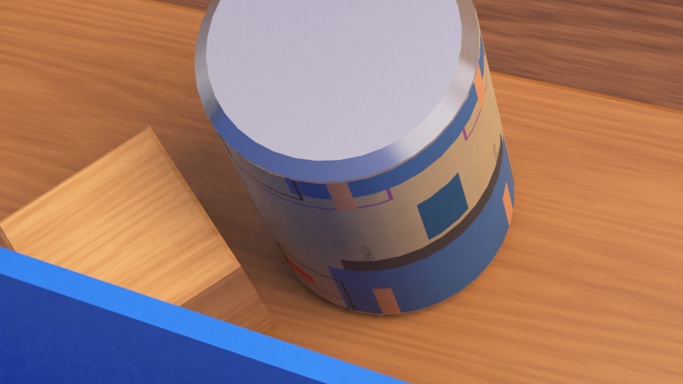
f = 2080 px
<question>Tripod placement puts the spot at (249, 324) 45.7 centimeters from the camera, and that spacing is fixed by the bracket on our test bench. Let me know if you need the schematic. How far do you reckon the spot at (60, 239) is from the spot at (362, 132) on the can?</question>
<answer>8.3 centimeters</answer>
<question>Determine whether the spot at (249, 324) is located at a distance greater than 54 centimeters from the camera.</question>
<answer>no</answer>
